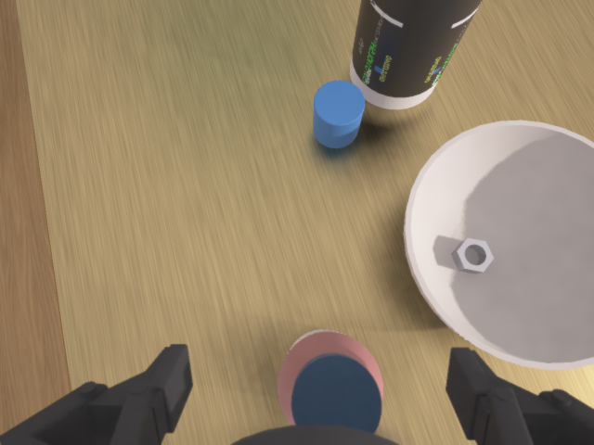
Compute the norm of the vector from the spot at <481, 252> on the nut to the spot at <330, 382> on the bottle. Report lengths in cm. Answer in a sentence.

A straight line from the spot at <481, 252> on the nut to the spot at <330, 382> on the bottle would be 15.4 centimeters long.

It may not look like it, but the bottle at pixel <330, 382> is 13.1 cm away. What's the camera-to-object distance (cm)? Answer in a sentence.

The bottle at pixel <330, 382> is at a depth of 13.1 centimeters.

